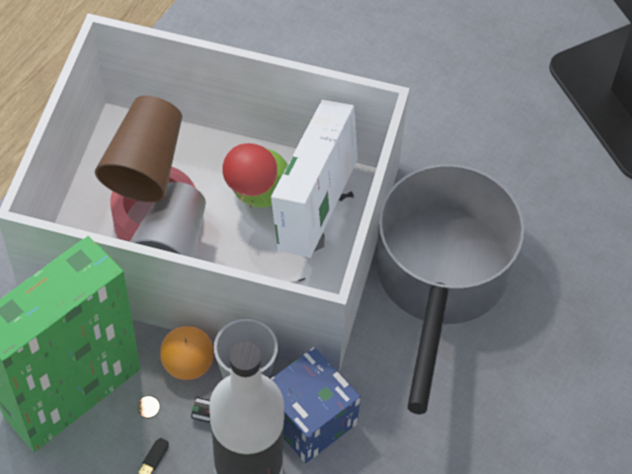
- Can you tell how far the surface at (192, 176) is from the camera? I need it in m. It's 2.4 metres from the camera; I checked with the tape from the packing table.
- 2.4 metres
